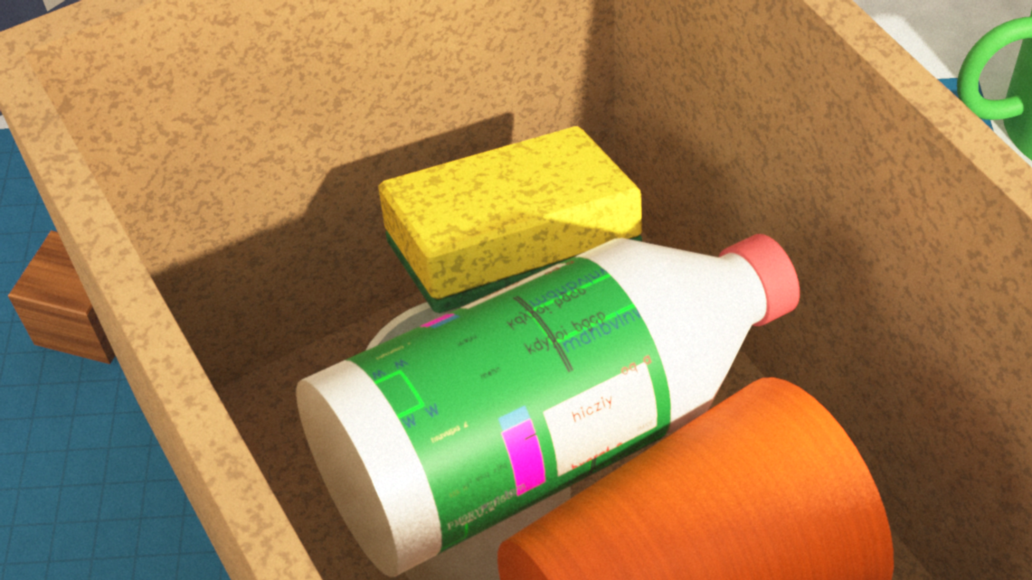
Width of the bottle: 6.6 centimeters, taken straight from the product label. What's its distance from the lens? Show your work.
Real span = 6.6 cm (from the question)
Opposite edges: (513, 284), (605, 467)
Span in the image = sqrt((605 - 513)**2 + (467 - 284)**2) = 205 px
Focal length ~ 1500 px
Depth = focal length * real span / span in the image = 1500 * 6.6 / 205 = 48.3 cm
